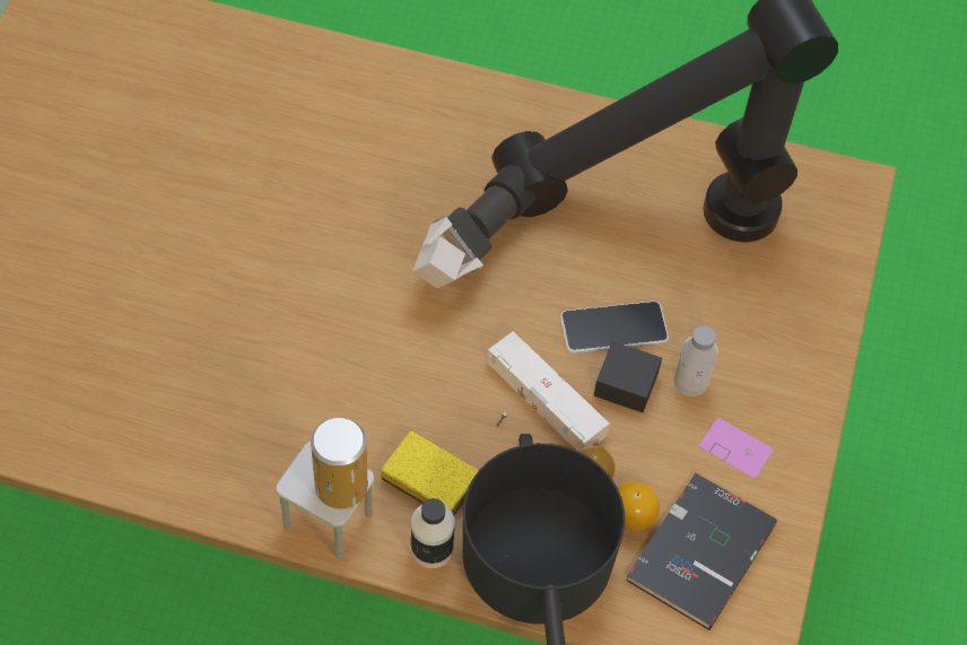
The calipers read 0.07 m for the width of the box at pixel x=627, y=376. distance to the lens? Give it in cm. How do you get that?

Physical size ≈ 7.0 cm, as given
Edges: (602, 368), (653, 385)
Size in the image = √((653 − 602)² + (385 − 368)²) = 54 px
Focal length ≈ 1670 px
Depth = focal length × physical size ÷ size in the image = 1670 × 7.0 ÷ 54 = 216.5 cm
